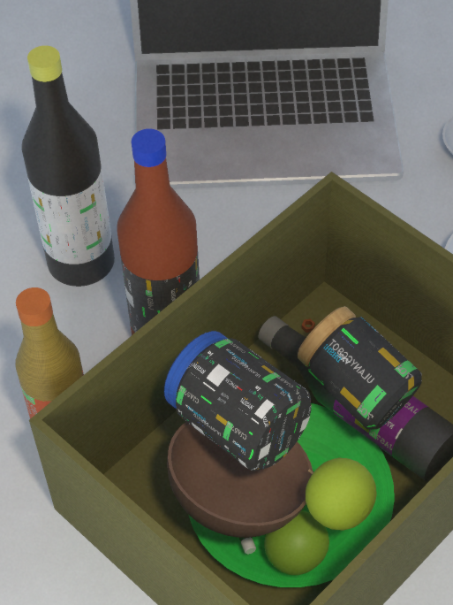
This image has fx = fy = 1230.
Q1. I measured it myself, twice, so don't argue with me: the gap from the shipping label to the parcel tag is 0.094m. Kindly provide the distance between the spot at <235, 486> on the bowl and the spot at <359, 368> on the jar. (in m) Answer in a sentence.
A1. My estimate is 0.164m.

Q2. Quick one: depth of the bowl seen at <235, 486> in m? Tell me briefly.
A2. Roughly 1.155m.

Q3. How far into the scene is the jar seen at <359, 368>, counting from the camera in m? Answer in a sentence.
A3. The depth is 1.119m.

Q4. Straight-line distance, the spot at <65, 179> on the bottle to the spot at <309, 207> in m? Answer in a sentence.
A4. They're about 0.244m apart.

